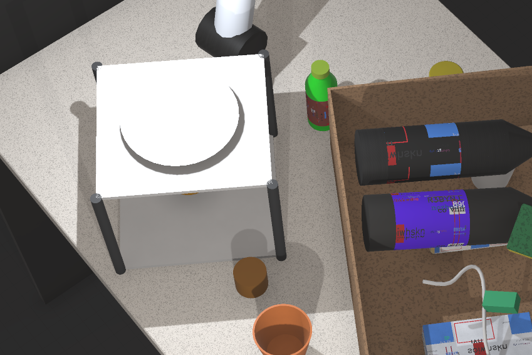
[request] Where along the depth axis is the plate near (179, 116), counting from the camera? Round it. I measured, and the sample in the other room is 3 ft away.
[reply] about 7 ft
